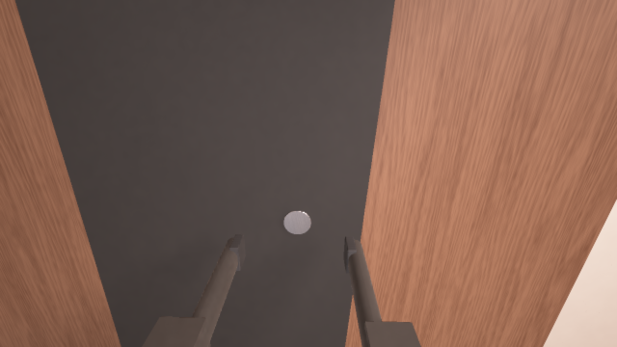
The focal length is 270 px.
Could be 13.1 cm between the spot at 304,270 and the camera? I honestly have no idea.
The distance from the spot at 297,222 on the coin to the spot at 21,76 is 20.4 cm.
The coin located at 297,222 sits 21.2 cm from the camera.
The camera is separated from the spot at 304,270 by 23.2 cm.
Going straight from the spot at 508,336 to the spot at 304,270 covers 20.7 cm.
